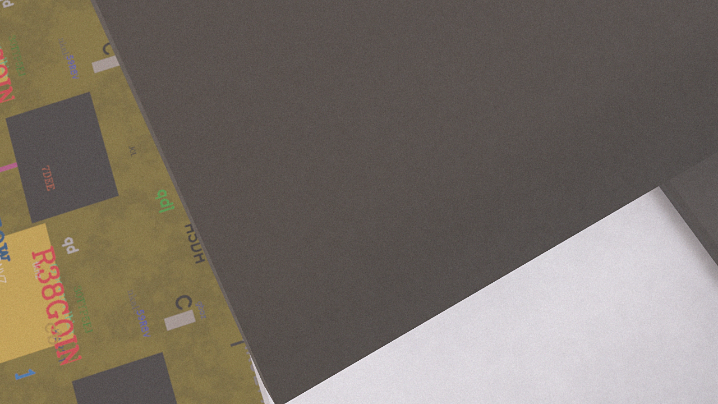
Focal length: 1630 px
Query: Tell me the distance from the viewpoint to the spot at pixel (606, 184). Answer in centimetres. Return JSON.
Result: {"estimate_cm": 49.2}
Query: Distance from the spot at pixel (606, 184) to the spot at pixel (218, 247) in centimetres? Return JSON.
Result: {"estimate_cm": 15.4}
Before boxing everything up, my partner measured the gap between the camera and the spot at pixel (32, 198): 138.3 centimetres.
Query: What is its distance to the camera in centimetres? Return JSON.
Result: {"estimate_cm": 138.3}
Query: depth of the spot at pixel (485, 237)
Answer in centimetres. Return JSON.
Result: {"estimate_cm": 47.4}
